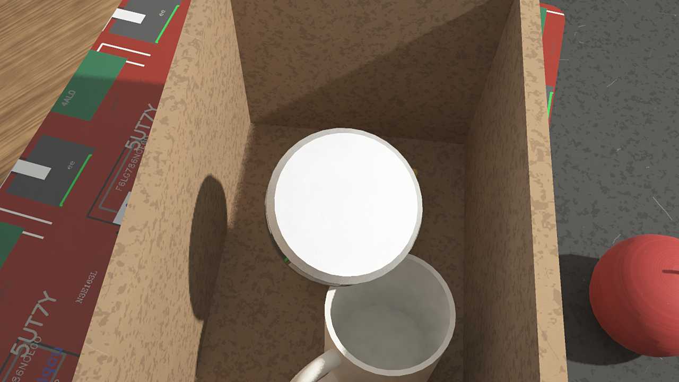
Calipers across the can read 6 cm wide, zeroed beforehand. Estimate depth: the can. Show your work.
Real size ≈ 6.0 cm (as stated)
Opposite edges: (263, 207), (421, 207)
Apparent size = 421 - 263 = 158 px
Focal length ≈ 630 px
Distance = focal length · real size / apparent size = 630 · 6.0 / 158 = 23.9 cm
